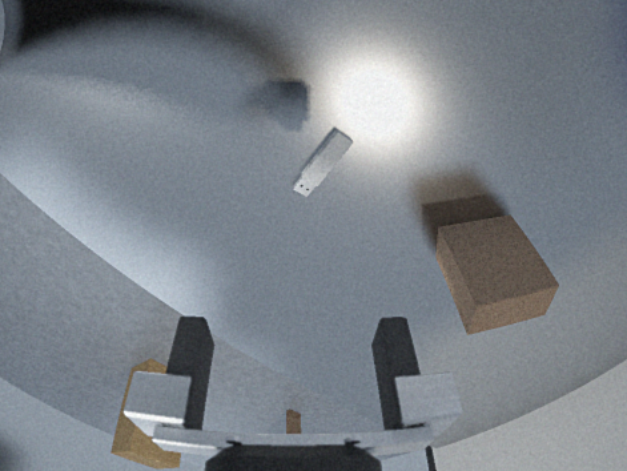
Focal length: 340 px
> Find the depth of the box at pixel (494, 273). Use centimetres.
23
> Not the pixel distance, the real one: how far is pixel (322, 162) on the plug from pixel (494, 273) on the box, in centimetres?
15
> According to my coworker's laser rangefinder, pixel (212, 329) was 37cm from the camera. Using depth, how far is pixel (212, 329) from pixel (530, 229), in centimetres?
37
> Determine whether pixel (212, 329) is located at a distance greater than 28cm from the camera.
yes
